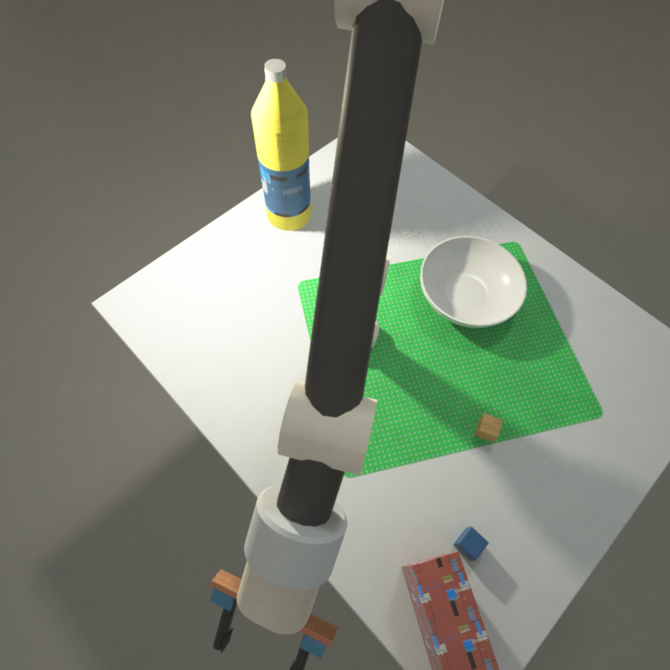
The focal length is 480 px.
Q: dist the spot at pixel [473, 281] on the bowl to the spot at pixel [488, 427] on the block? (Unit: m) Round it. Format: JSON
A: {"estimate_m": 0.28}
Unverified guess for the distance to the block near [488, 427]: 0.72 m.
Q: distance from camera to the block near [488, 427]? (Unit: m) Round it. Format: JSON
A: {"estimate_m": 0.74}
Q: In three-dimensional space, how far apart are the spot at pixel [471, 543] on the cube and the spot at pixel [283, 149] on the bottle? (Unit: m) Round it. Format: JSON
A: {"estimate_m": 0.65}
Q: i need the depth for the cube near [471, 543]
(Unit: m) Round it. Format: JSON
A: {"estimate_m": 0.67}
